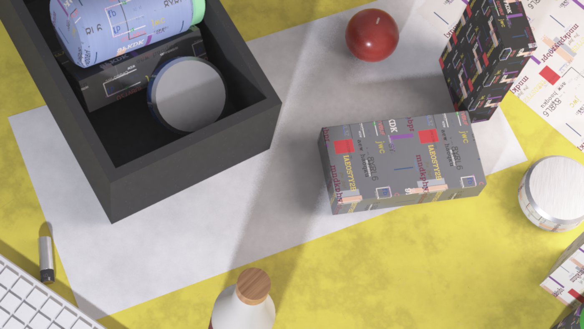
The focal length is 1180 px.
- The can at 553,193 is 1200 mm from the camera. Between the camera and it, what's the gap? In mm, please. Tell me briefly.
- 1200 mm from the camera.
